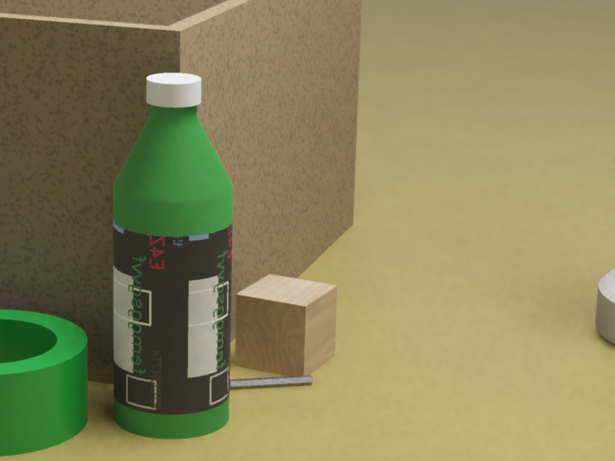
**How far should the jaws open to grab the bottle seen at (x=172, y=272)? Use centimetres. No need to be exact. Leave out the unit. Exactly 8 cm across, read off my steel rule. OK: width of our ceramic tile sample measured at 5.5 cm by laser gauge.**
8

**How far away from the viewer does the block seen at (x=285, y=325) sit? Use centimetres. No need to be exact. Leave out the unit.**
133

